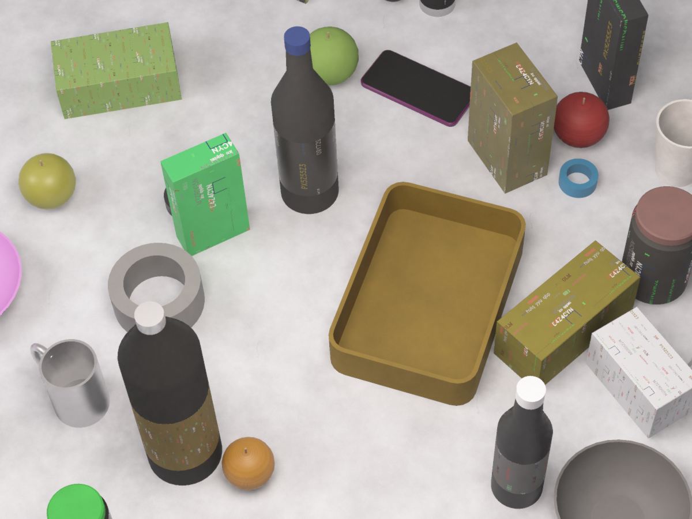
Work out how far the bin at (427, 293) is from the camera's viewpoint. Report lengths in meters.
1.92 meters
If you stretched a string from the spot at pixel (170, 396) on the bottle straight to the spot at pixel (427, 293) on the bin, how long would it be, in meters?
0.43 meters
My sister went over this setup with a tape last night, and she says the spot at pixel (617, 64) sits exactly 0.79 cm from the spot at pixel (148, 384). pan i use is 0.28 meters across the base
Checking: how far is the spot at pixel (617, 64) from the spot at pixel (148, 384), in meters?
0.79 cm can't be right. It looks like about 0.79 meters.
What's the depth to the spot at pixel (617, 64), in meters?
2 meters
